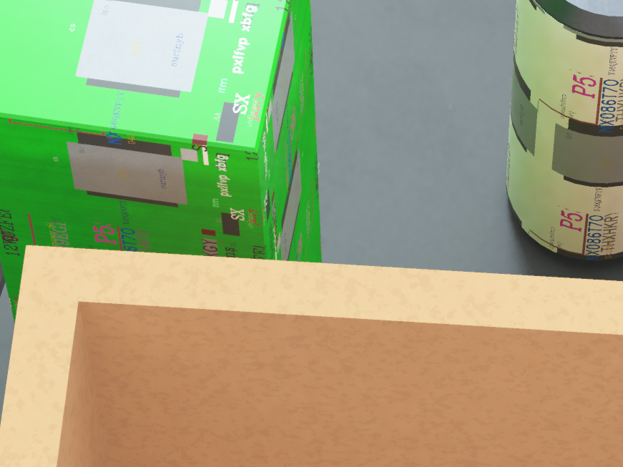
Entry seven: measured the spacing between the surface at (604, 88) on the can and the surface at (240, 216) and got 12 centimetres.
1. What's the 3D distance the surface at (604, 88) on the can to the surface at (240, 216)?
12 centimetres
